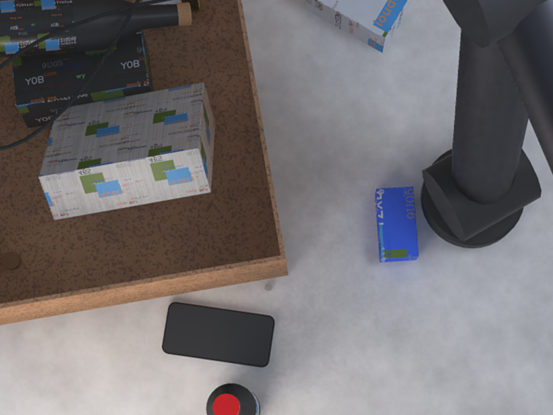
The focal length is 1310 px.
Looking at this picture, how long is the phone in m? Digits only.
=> 0.14
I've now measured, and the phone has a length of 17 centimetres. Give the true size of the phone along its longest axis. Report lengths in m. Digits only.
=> 0.17
